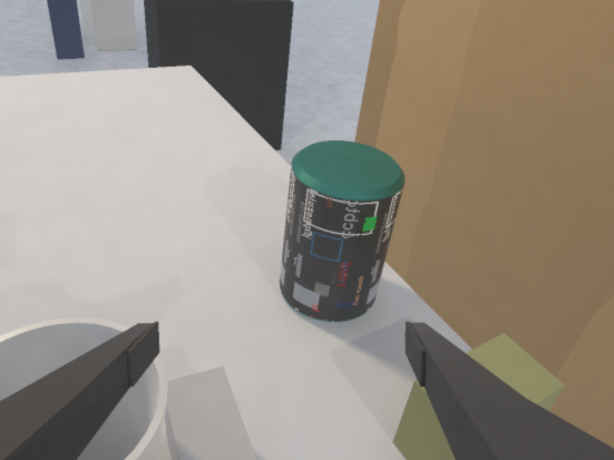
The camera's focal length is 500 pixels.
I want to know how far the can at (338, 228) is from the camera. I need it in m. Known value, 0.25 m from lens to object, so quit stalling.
0.25 meters
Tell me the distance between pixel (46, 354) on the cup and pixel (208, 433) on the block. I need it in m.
0.064 meters
